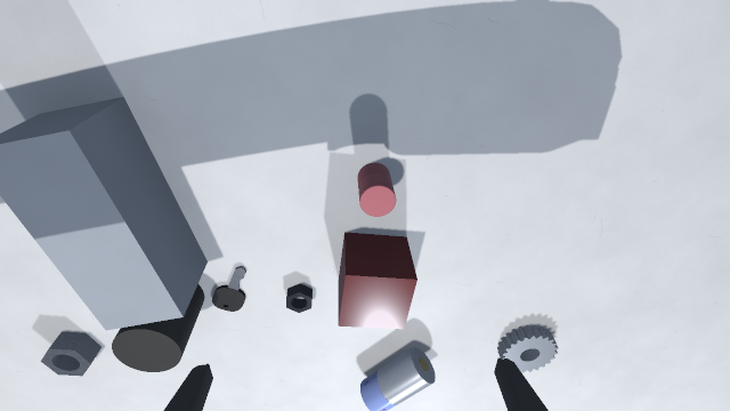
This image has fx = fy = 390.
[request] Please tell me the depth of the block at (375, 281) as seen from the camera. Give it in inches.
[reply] Around 9.7 in
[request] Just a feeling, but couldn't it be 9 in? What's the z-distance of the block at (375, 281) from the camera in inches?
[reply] Around 9.7 in
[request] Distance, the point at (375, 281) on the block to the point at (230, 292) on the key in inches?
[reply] Around 4.9 in
